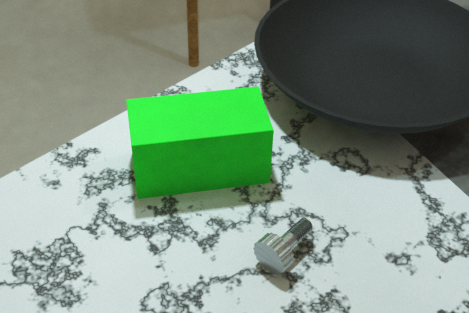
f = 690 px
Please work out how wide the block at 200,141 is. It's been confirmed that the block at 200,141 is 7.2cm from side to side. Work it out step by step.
Physical span ≈ 7.2 cm (from the question)
So the width is 7.2 cm.
